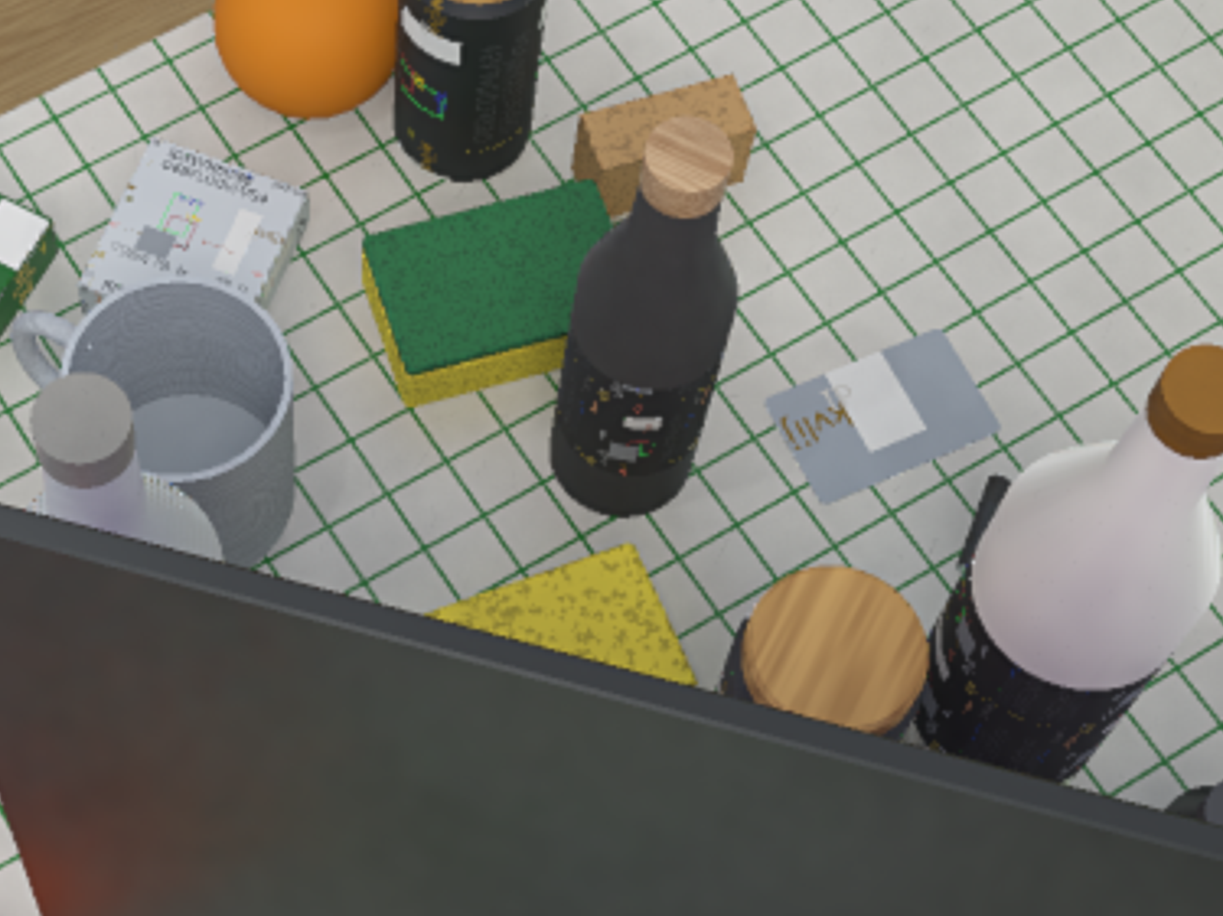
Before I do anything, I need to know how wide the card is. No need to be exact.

5 cm

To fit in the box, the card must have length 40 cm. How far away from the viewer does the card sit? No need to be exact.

113 cm

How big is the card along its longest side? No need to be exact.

8 cm

